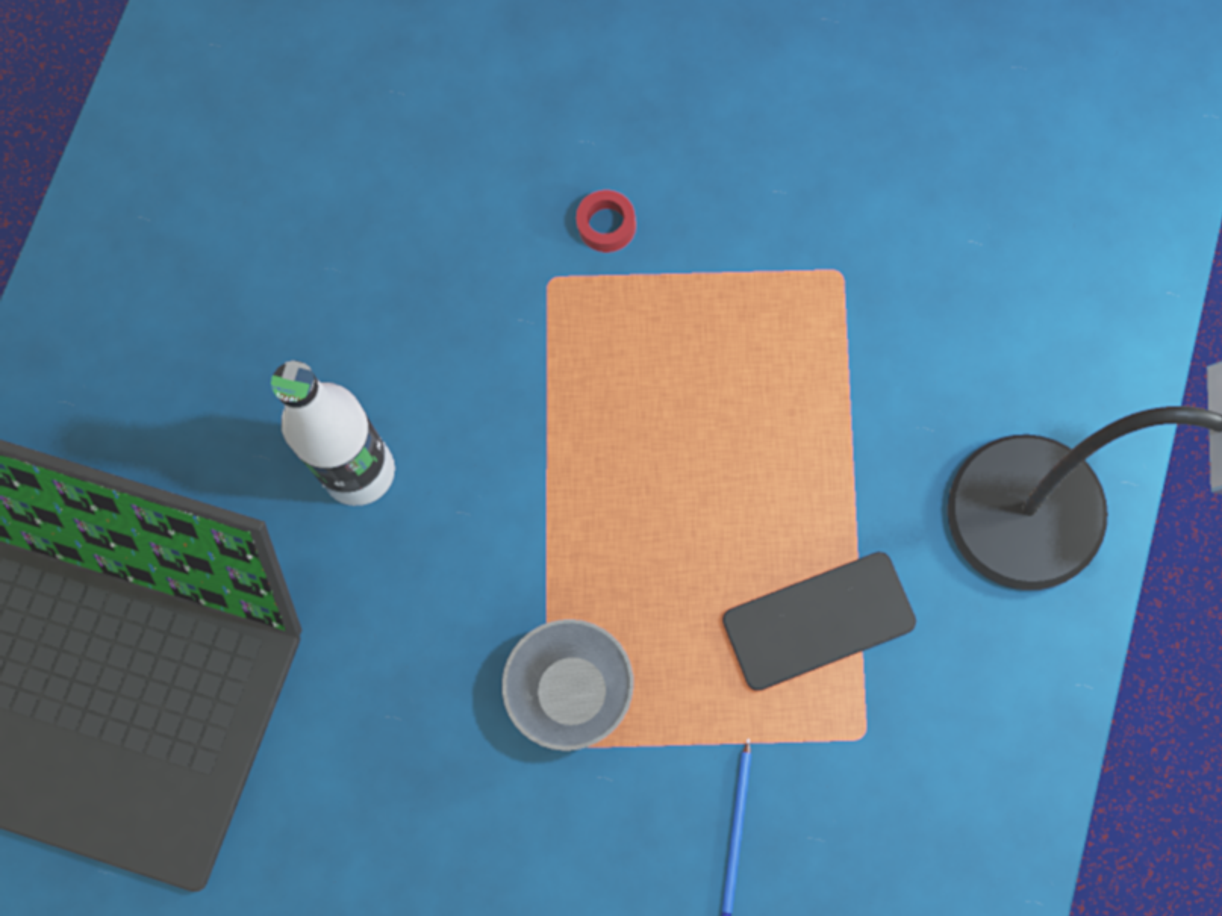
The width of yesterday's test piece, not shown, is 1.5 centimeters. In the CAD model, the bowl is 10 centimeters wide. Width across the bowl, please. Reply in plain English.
10 centimeters wide.
